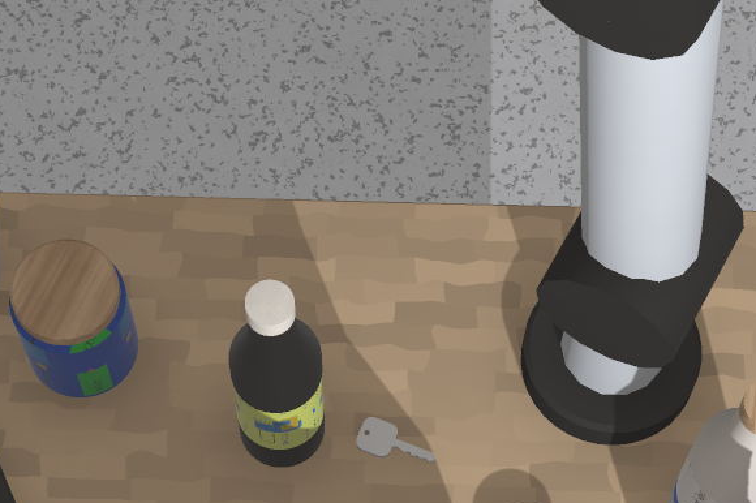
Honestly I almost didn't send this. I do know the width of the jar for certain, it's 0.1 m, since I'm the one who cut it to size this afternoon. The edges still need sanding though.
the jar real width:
0.1 m
